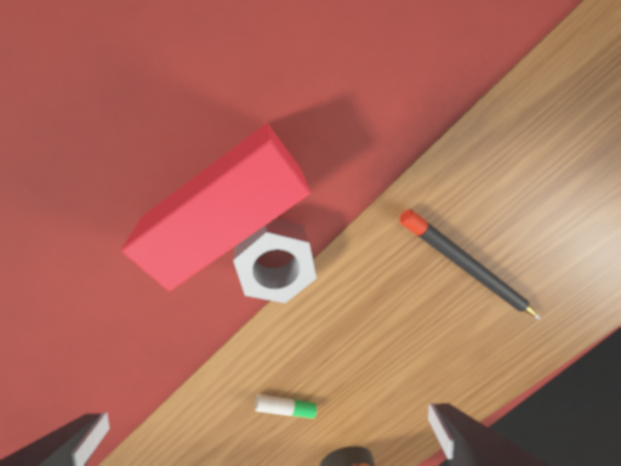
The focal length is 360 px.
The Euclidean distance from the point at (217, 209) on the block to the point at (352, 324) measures 130 mm.
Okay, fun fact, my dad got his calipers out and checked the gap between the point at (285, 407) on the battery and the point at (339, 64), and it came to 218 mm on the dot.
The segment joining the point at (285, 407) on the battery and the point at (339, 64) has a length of 218 mm.
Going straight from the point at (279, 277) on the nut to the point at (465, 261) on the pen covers 110 mm.
